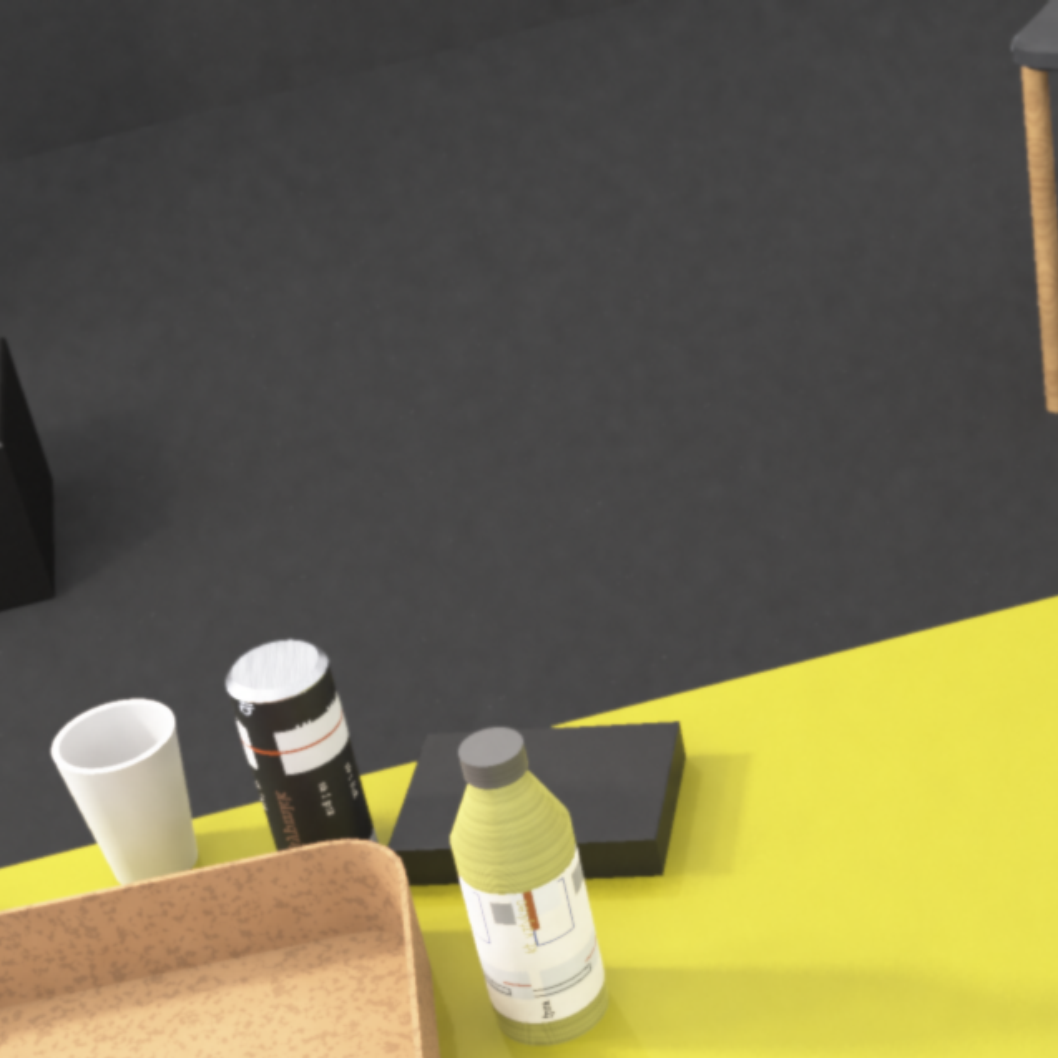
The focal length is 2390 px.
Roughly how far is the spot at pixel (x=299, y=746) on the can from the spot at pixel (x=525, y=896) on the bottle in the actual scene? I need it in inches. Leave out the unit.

7.1

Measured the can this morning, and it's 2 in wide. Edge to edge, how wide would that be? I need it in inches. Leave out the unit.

2

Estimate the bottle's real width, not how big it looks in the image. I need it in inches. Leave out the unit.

2.1

